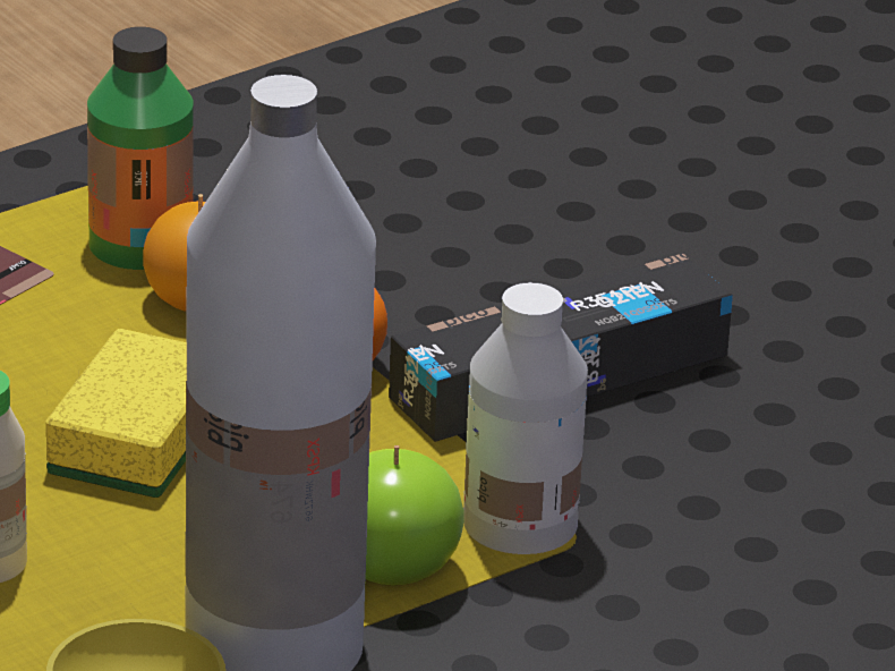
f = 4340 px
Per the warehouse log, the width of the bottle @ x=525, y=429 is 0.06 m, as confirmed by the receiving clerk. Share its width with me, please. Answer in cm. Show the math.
Actual span ~ 6.0 cm (from the question)
So the width is 6.0 cm.
